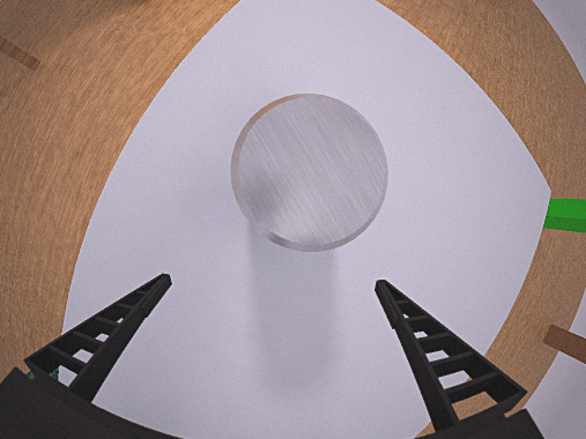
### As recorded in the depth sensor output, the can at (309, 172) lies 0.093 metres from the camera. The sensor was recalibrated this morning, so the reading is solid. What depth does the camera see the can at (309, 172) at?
0.093 metres

